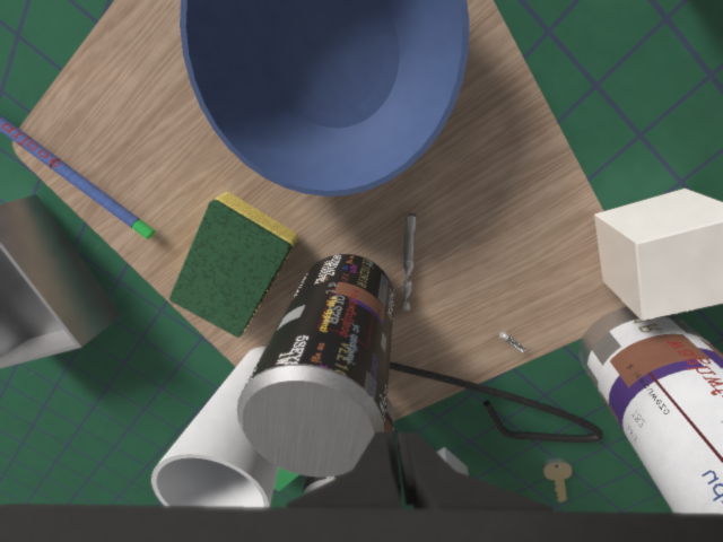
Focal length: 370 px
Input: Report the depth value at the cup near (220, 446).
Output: 8.1 inches.
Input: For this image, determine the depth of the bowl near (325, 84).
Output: 8.2 inches.
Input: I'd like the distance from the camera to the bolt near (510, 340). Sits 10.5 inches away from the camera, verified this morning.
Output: 10.5 inches.
